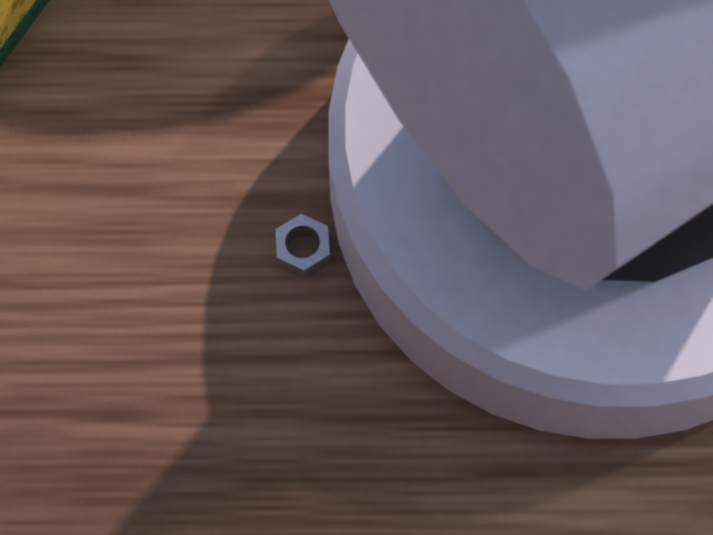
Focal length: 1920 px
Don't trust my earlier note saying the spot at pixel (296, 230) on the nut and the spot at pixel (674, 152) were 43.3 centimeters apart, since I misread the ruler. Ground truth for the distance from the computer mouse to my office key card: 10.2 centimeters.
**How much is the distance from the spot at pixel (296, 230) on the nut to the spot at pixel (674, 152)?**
17.7 centimeters

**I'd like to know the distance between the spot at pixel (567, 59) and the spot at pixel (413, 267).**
14.7 centimeters

